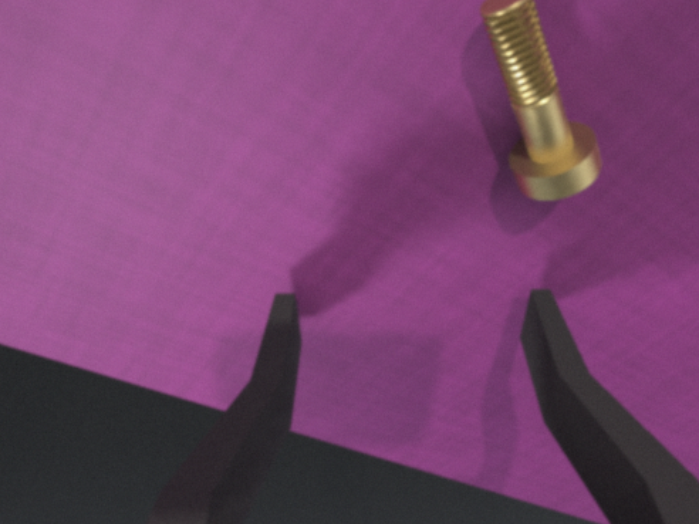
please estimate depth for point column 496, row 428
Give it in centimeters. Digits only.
21.7
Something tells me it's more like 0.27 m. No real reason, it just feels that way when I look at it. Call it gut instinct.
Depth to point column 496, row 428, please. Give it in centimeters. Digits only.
21.7
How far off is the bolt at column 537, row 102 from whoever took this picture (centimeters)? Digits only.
10.6
